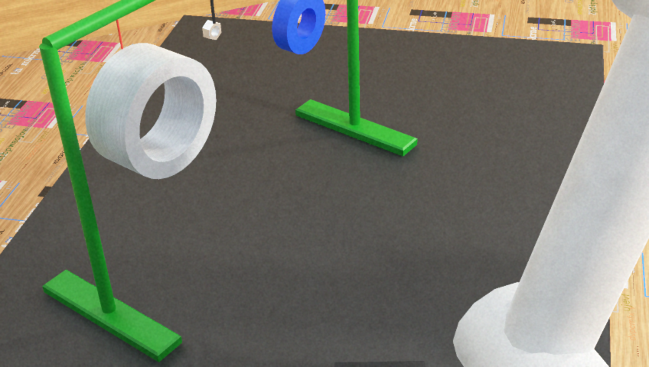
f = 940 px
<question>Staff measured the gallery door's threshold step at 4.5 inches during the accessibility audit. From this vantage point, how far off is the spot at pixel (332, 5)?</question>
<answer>approx. 120.5 inches</answer>
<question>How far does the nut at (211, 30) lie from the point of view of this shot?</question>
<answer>approx. 34.3 inches</answer>
